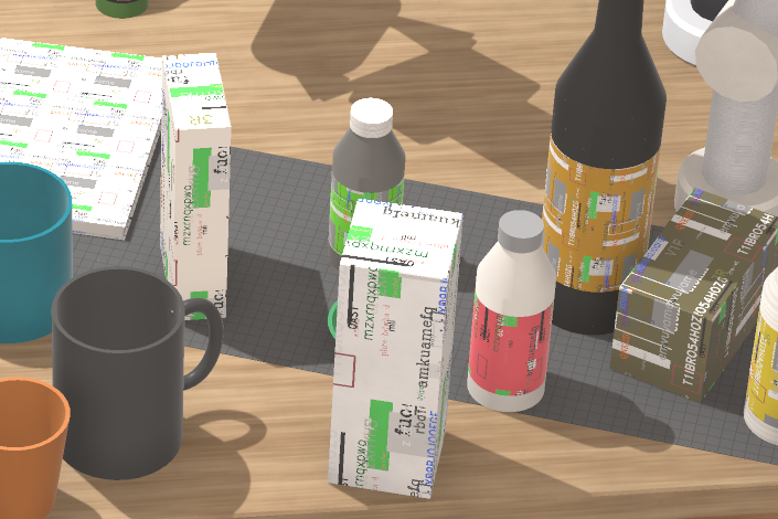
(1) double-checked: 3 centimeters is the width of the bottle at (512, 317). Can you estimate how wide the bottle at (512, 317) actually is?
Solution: 3 centimeters
